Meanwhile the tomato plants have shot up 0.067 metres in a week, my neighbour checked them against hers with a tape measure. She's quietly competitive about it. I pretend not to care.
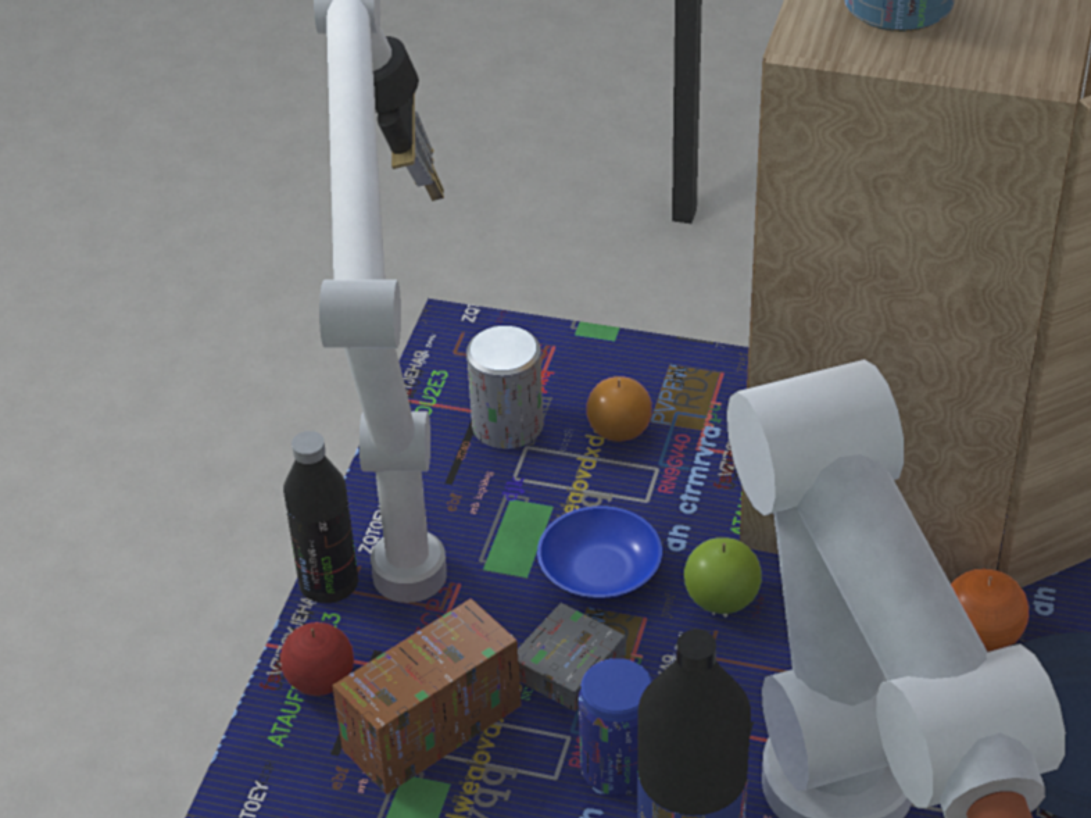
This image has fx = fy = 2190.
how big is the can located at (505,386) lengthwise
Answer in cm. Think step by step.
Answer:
Distance ≈ 222.6 cm
Endpoints: (502, 326), (507, 447)
Apparent size = √((507 - 502)² + (447 - 326)²) = 121 px
Actual size = distance · apparent size / focal length = 222.6 · 121 / 2190 = 12.3 cm
